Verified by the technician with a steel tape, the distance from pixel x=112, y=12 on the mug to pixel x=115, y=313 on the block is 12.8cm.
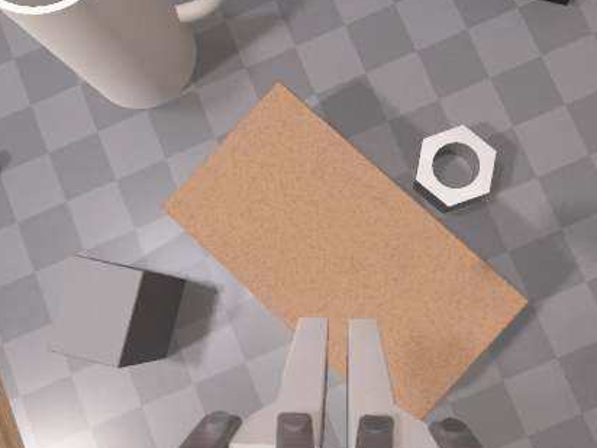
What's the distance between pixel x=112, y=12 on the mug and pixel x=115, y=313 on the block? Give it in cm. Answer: Straight line: 12.8cm.
